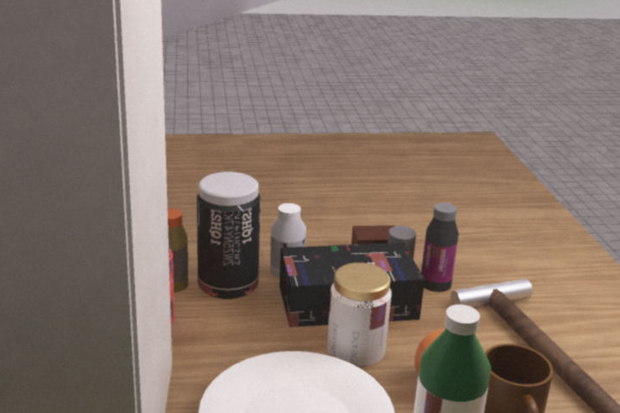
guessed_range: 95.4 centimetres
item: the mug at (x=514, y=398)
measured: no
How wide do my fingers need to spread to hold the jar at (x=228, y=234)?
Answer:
approximately 8 centimetres
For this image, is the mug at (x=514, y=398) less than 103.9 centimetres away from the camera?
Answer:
yes
